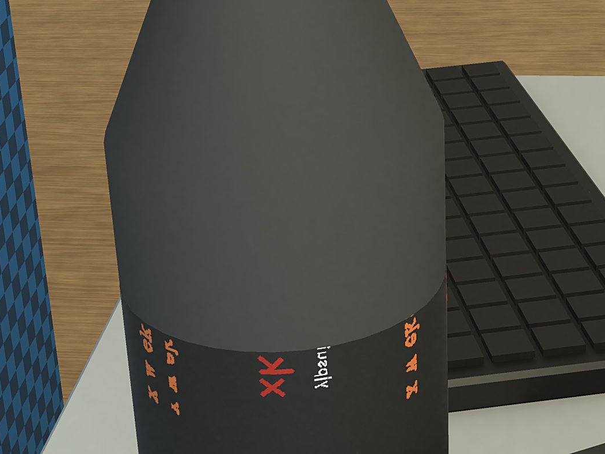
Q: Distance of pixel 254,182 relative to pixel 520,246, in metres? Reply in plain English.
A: The 3D distance between pixel 520,246 and pixel 254,182 comes to 0.353 m.
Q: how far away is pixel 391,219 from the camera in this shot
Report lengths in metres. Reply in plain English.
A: The distance from the camera to pixel 391,219 is 0.347 m.
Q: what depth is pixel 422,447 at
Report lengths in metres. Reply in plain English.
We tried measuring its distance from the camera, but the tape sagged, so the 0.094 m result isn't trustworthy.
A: The distance from the camera to pixel 422,447 is 0.381 m.
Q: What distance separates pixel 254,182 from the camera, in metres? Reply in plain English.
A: Seen from the camera, pixel 254,182 lies at a depth of 0.335 m.
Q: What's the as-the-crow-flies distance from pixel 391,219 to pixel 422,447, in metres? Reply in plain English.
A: From pixel 391,219 to pixel 422,447 it is 0.063 m.
